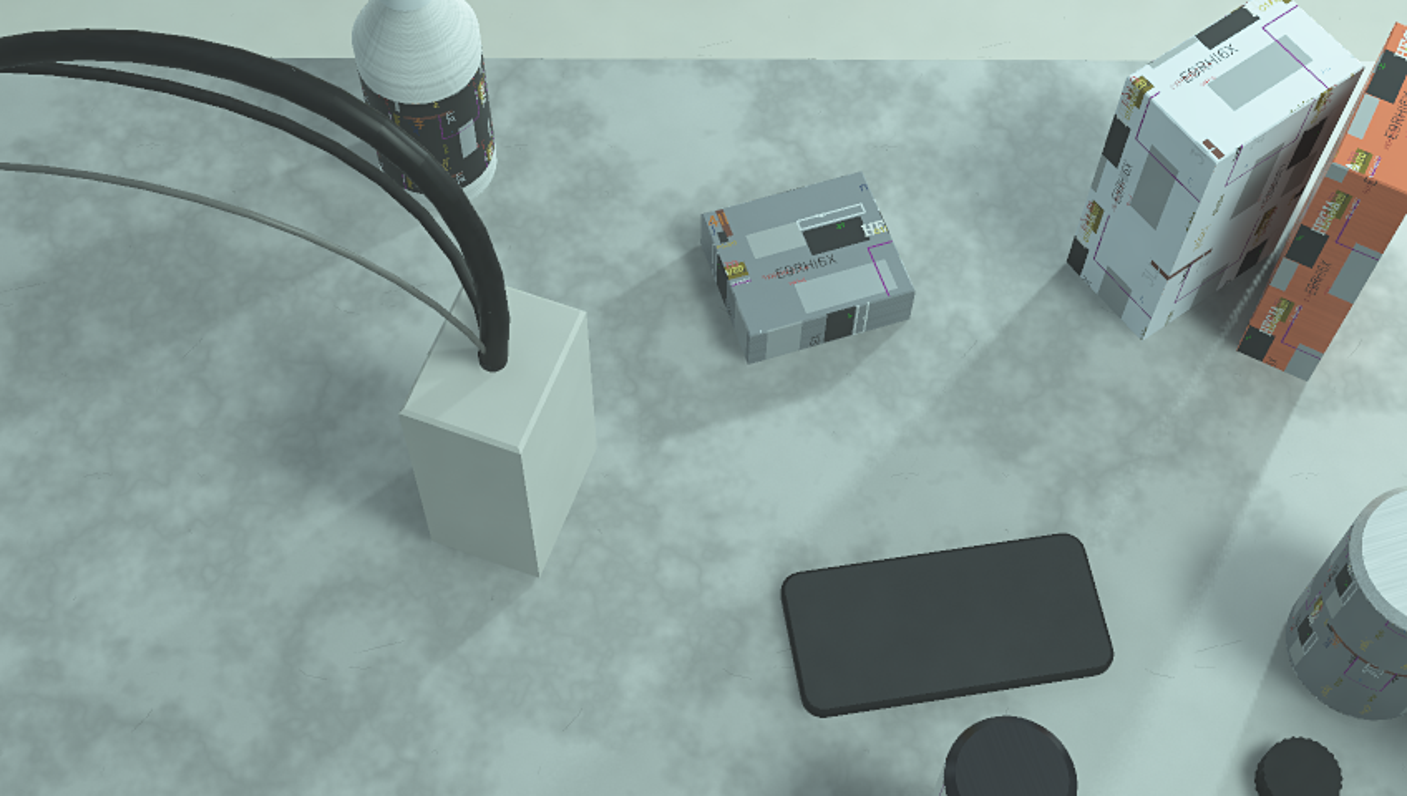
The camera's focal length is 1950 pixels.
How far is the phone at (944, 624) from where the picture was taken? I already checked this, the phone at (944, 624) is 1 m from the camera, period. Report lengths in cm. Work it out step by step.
Depth = 100.0 cm (given)
No estimate is needed, so the answer is 100.0 cm.
